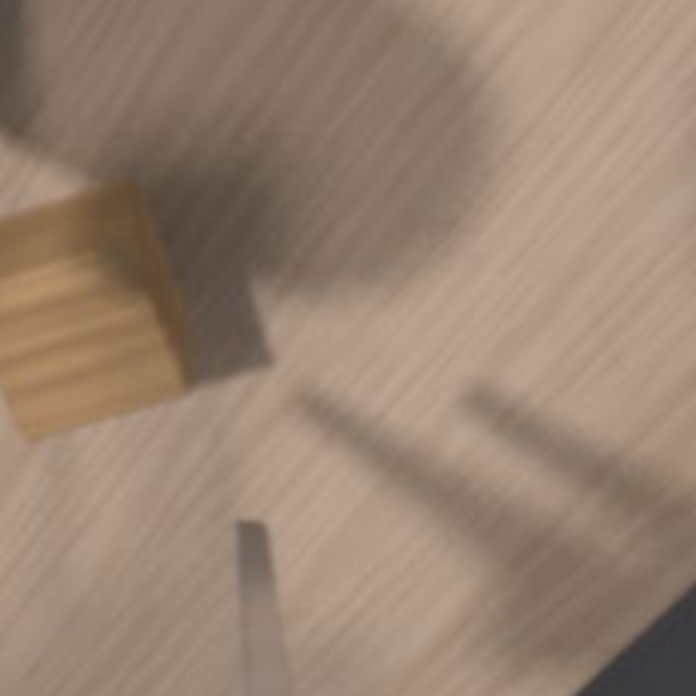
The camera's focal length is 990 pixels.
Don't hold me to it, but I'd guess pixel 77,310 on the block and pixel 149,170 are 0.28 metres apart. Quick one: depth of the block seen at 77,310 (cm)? 15.2 centimetres
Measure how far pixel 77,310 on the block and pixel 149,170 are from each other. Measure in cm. 3.4 centimetres
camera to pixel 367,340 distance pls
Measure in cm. 20 centimetres
